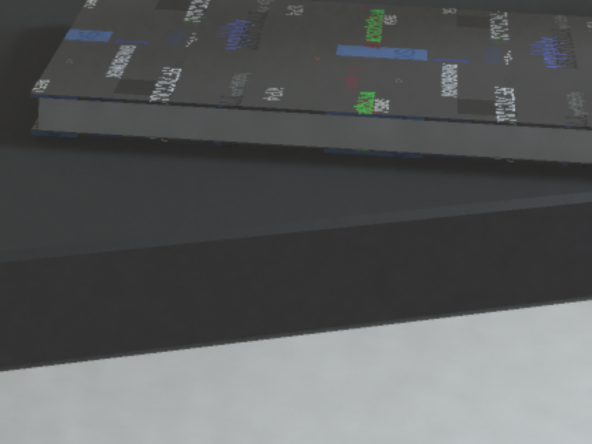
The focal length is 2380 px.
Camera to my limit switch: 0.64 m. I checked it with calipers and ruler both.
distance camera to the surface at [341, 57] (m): 0.676
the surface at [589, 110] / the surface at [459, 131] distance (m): 0.037
